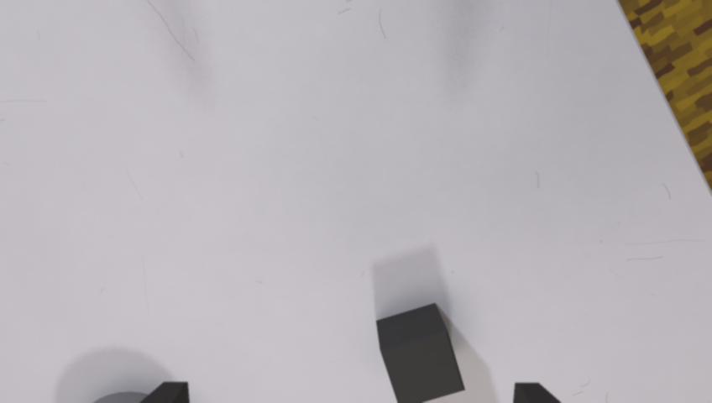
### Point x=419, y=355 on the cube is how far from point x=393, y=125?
83 mm

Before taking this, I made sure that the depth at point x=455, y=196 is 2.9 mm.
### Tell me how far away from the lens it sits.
Roughly 181 mm. The 2.9 mm figure must have the wrong number or unit.

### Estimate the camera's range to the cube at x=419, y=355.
167 mm

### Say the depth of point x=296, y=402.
198 mm

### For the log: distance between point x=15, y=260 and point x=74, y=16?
95 mm

